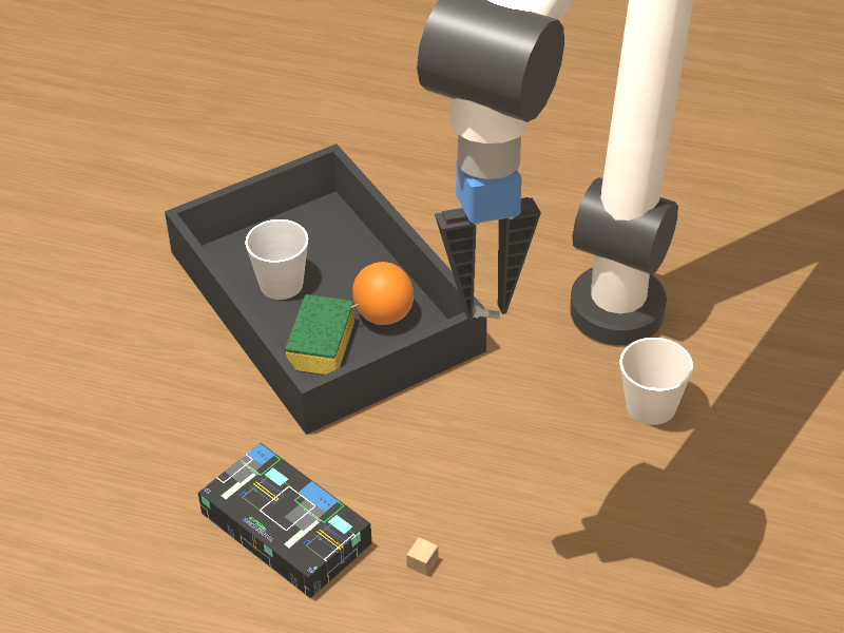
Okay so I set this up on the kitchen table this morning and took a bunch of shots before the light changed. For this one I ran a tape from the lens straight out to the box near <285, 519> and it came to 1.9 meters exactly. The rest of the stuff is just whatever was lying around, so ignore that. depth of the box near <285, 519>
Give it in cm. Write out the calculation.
Depth = 190.0 cm (given)
No estimate is needed, so the answer is 190.0 cm.
